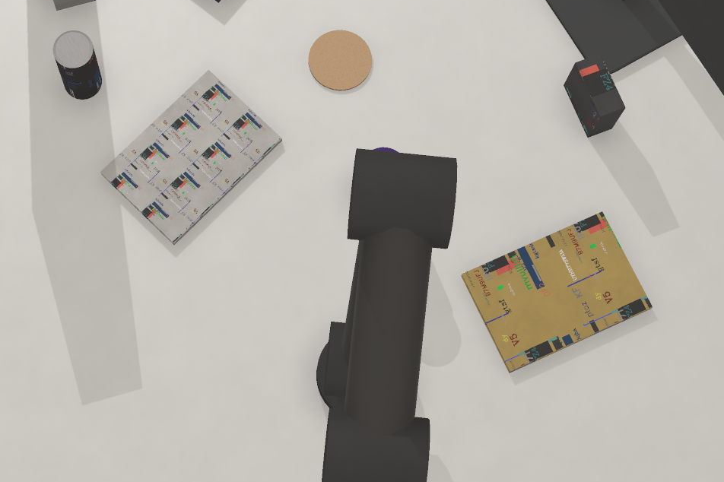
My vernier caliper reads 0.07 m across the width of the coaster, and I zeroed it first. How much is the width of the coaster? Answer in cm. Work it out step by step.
Physical span = 7.0 cm (from the question)
So the width is 7.0 cm.
